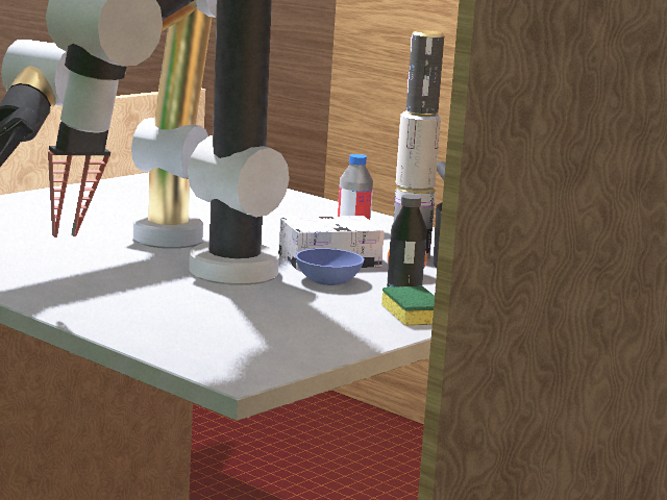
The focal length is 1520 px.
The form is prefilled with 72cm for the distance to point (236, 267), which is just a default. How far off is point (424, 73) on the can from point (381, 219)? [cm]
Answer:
Around 42cm
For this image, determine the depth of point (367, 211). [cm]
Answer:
Around 266cm
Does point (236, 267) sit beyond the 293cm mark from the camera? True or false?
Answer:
False
